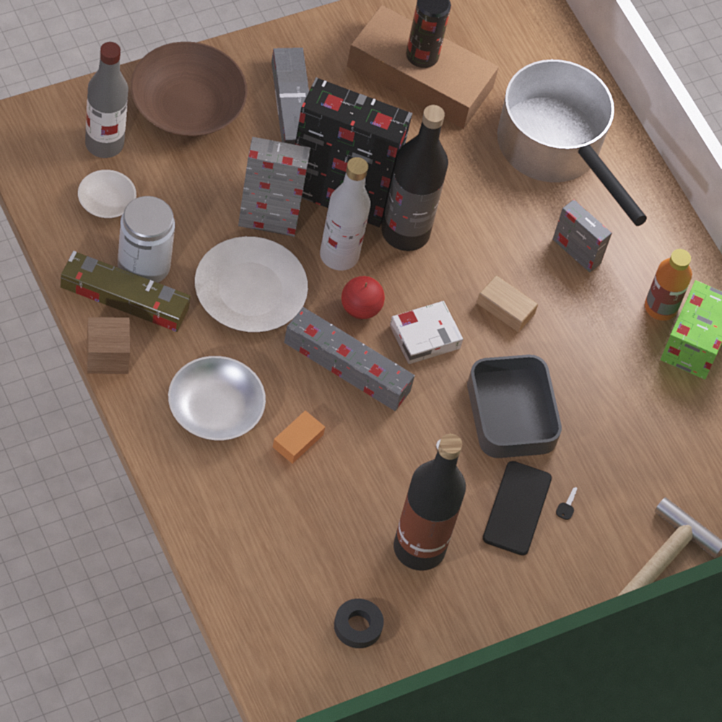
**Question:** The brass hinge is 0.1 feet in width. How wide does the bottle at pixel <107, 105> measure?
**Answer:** Looks like 0.2 feet.

